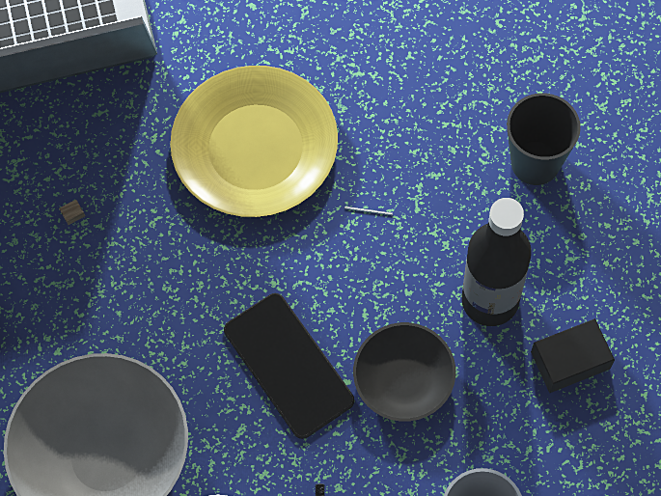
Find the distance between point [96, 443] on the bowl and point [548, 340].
Around 0.46 m
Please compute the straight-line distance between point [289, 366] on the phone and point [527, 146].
Around 0.35 m
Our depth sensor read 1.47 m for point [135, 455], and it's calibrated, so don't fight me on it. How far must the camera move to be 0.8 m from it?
0.67 m
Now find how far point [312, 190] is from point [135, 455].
Around 0.33 m
